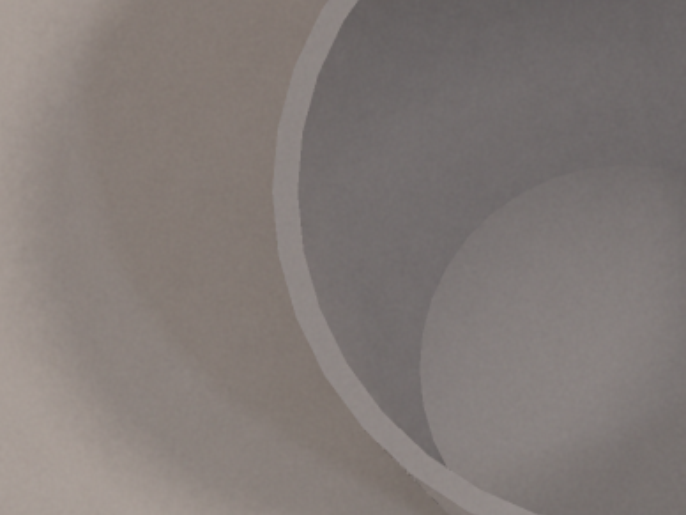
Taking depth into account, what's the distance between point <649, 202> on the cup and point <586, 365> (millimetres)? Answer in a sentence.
Taking depth into account, point <649, 202> on the cup and point <586, 365> are 25 mm apart.
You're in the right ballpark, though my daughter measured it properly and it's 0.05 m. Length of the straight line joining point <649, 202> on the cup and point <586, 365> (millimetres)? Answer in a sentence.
The vector from point <649, 202> on the cup to point <586, 365> has a length of 50 mm.
